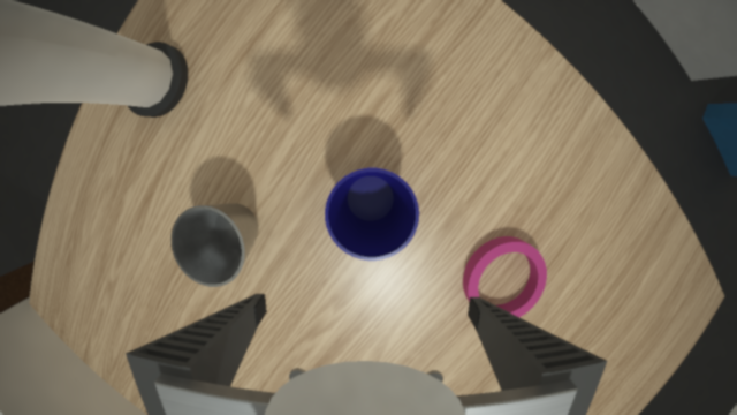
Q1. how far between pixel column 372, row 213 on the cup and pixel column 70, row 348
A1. That's roughly 59.1 cm.

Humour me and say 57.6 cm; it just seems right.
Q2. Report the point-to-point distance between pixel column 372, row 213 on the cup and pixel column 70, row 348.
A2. That's roughly 59.1 cm.

